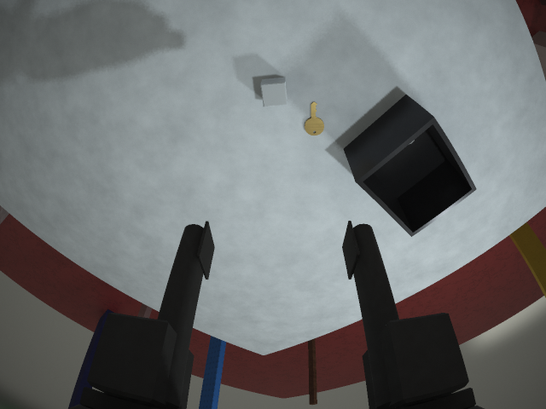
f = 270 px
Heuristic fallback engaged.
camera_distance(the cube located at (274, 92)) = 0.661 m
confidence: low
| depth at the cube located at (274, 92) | 0.315 m. |
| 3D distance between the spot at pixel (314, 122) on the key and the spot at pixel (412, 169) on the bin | 0.181 m. |
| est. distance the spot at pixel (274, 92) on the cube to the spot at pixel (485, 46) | 0.321 m. |
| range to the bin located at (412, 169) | 0.401 m. |
